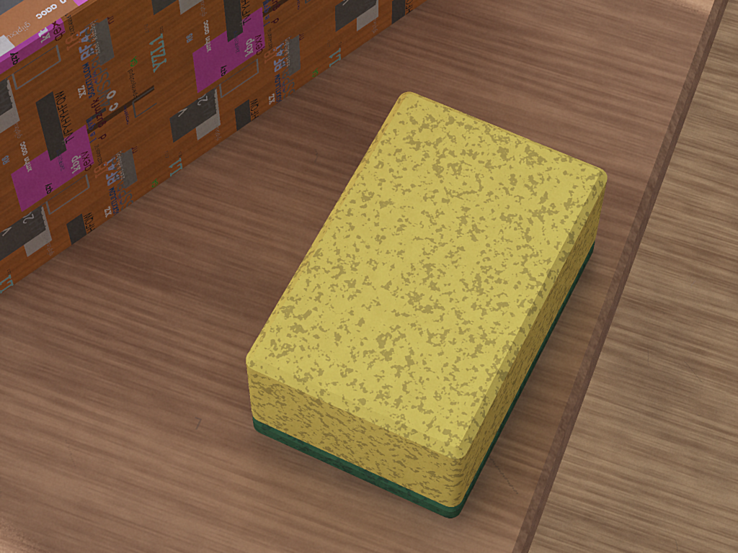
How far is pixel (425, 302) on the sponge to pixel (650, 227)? 967 mm
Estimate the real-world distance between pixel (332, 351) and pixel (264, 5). 96 mm
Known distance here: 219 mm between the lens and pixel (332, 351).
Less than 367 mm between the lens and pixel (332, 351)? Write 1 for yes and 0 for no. 1
